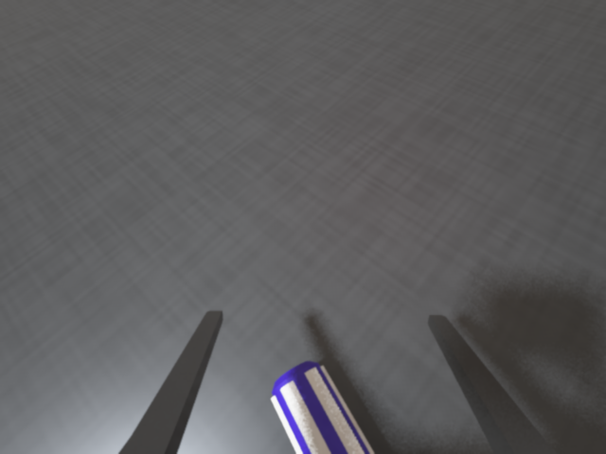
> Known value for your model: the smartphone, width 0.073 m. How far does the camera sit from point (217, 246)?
about 0.208 m
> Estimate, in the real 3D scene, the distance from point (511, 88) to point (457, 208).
about 0.14 m
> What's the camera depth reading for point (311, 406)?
about 0.134 m
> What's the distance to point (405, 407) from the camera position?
about 0.155 m
